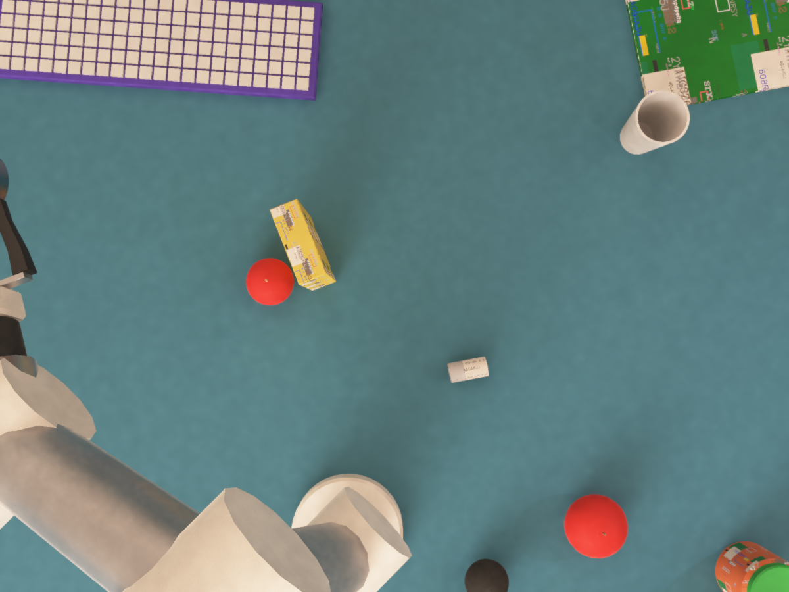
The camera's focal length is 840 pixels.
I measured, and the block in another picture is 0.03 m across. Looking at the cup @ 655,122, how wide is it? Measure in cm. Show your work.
Distance from the camera ≈ 105.6 cm
Edge pixels: (620, 133), (687, 108)
Apparent size = √((687 − 620)² + (133 − 108)²) = 72 px
Real size = distance from the camera × apparent size / focal length = 105.6 × 72 / 840 = 9.1 cm
